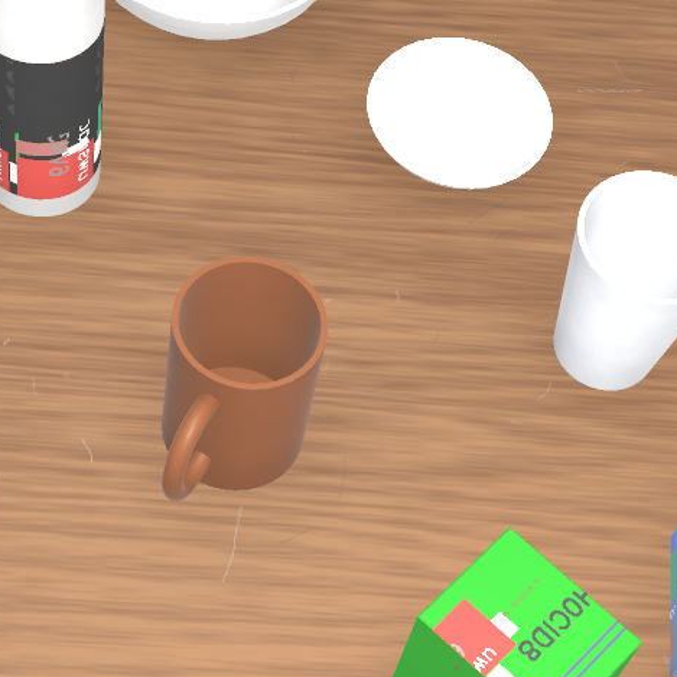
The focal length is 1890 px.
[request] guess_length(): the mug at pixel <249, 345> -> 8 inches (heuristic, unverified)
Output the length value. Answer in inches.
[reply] 5 inches
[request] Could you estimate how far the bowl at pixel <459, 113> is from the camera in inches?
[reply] 41 inches
